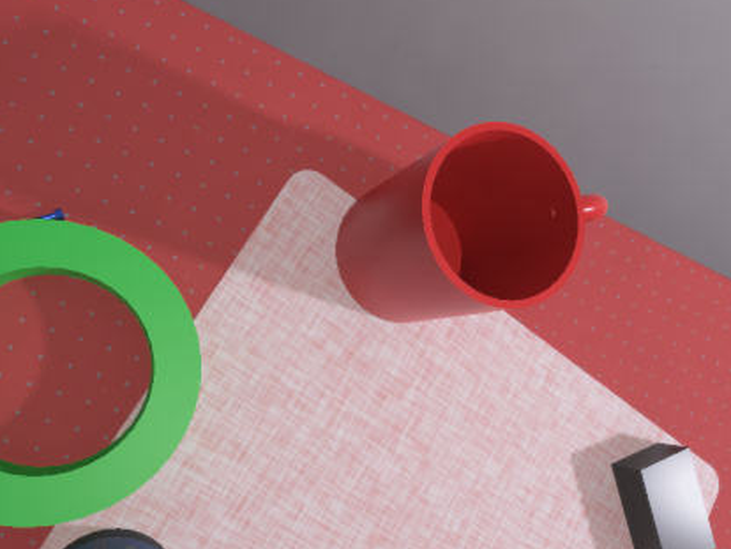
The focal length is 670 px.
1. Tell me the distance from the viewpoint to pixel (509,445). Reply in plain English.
The range from the camera to pixel (509,445) is 33.3 cm.
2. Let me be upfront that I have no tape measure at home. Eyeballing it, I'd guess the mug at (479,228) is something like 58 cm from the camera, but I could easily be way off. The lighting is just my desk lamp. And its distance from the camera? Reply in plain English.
The z-distance from the camera to the mug at (479,228) is 31.3 cm.
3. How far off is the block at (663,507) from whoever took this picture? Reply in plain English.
In camera coordinates, the block at (663,507) has a depth of 33.5 cm.
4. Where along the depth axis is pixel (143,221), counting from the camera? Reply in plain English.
The depth of pixel (143,221) is 28.4 cm.
